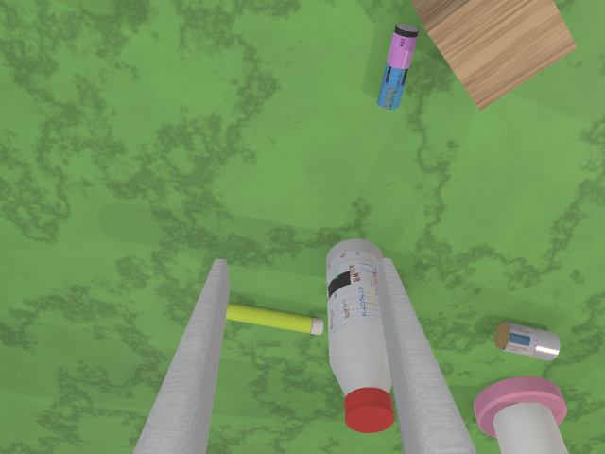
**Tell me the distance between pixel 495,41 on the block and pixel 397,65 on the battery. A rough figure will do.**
Around 7 cm.

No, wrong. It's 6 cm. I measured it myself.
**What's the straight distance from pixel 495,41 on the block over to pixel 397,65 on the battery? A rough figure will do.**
6 cm.

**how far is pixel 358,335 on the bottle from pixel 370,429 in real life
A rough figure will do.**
Around 5 cm.

